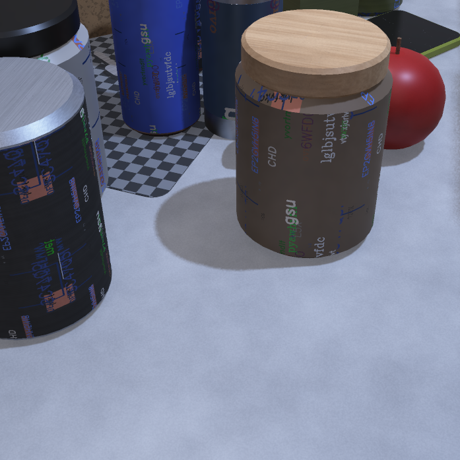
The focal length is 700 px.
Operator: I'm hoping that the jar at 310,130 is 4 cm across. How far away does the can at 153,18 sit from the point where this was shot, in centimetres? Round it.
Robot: 41 cm
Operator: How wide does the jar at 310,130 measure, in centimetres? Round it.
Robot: 7 cm
